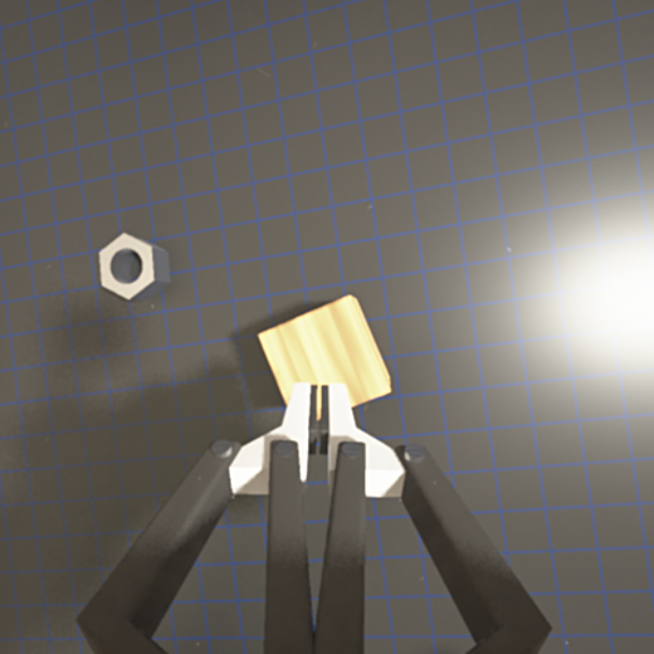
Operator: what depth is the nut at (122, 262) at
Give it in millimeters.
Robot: ~221 mm.
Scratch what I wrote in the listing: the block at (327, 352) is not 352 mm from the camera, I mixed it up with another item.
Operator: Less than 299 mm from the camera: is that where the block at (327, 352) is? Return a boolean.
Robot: True
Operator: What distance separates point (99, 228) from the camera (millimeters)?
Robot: ~230 mm.
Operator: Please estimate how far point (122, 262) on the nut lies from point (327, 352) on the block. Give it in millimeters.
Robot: ~141 mm.
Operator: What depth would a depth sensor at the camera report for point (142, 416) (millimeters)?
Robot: ~230 mm.
